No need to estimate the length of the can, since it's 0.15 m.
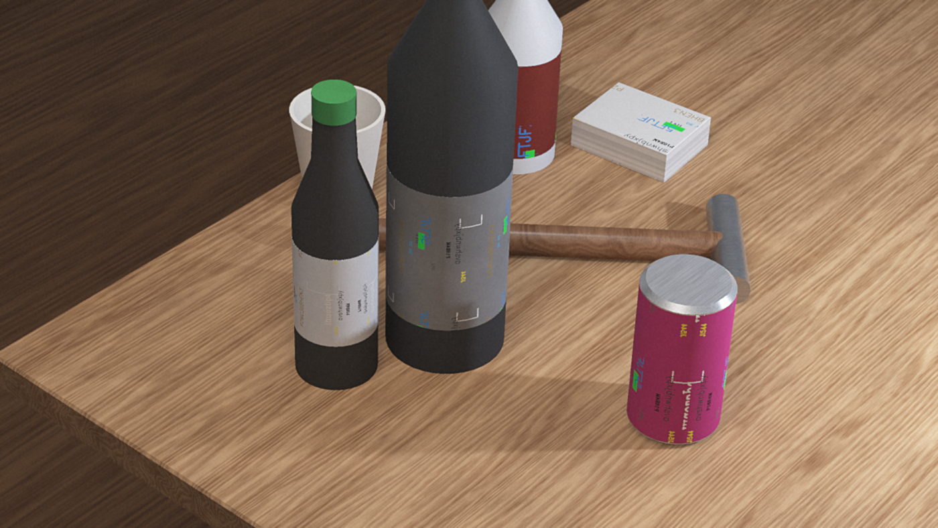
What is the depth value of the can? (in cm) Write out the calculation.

Physical span ≈ 15.0 cm (from the question)
Endpoints: (672, 444), (691, 254)
Span in the image = √((691 - 672)² + (444 - 254)²) = 191 px
Focal length ≈ 2070 px
Distance from the camera = focal length · physical span / span in the image = 2070 · 15.0 / 191 = 162.6 cm
